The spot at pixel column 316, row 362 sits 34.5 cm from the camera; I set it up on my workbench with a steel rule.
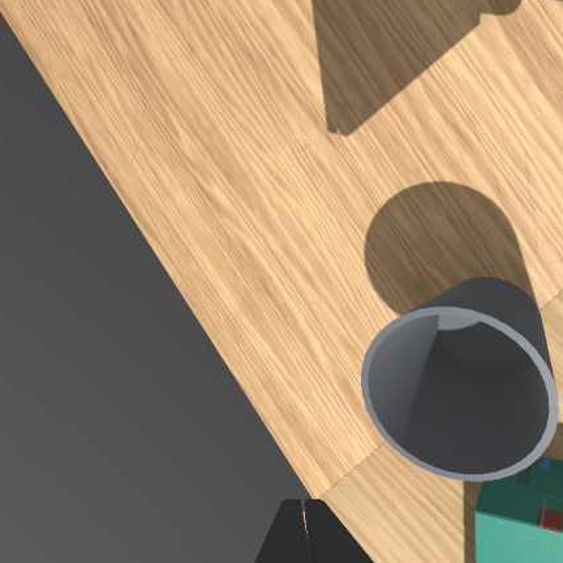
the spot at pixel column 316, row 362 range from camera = 34.5 cm
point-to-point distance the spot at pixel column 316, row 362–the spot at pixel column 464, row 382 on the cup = 9.2 cm
